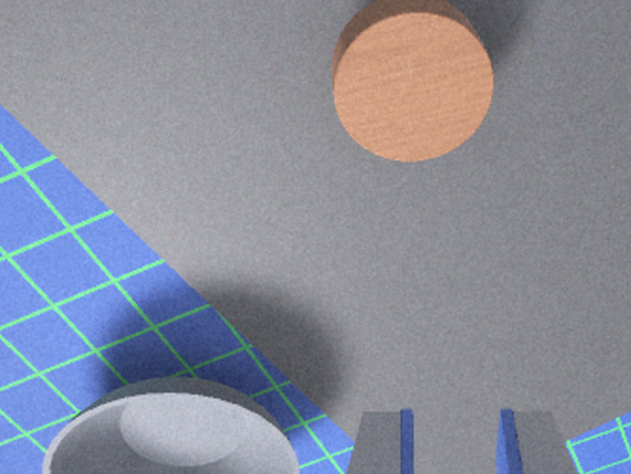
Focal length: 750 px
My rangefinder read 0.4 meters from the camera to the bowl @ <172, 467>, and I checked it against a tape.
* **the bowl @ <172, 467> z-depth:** 0.4 meters
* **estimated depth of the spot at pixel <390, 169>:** 0.3 meters
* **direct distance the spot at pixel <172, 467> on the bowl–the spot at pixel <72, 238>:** 0.14 meters
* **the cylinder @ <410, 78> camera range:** 0.26 meters
